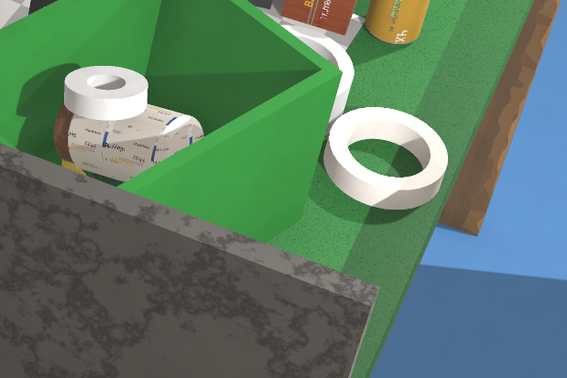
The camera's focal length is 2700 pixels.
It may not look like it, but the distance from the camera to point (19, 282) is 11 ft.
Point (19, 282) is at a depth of 11 ft.
